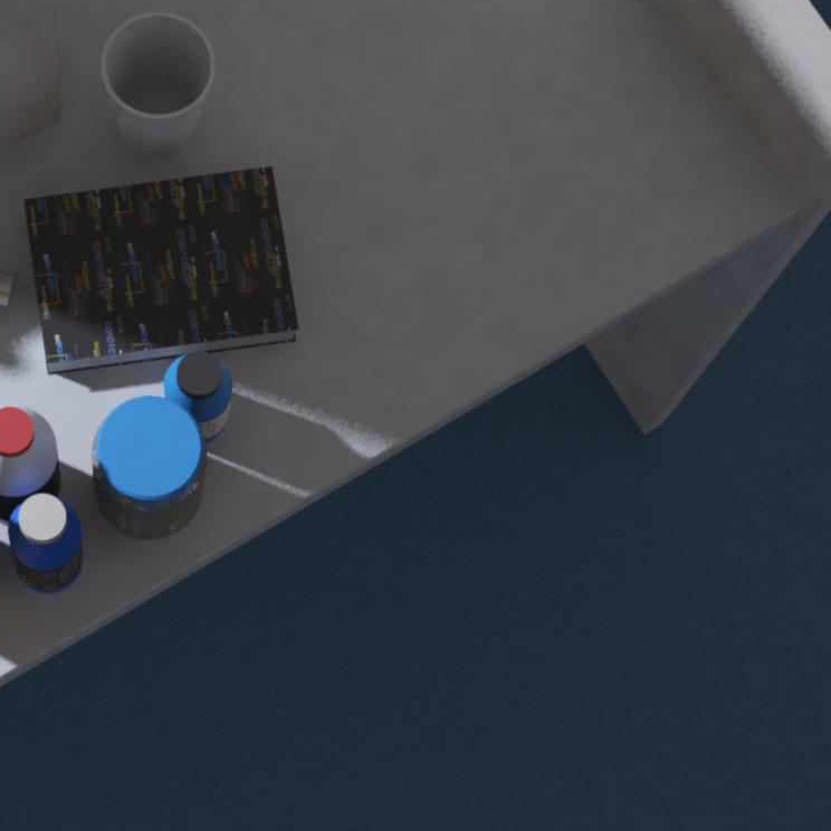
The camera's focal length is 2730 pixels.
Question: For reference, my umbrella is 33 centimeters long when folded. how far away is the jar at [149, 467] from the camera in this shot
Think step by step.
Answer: Physical span ≈ 7.2 cm
Edge pixels: (93, 467), (206, 467)
Span in pixels = 206 − 93 = 113 px
Distance = focal length × physical span ÷ span in pixels = 2730 × 7.2 ÷ 113 = 173.9 cm
